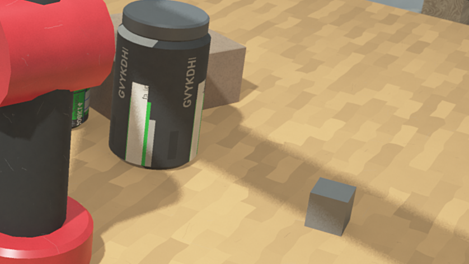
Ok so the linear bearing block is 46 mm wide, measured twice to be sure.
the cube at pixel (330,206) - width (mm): 37
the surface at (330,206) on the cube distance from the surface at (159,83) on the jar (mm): 182
